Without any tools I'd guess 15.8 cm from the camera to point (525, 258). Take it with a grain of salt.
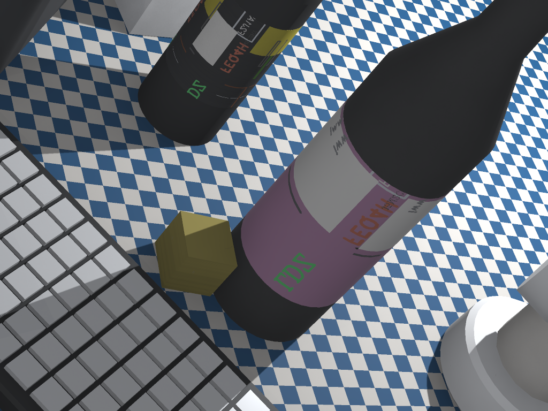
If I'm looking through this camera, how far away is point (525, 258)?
97.6 cm
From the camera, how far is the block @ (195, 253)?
74.2 cm
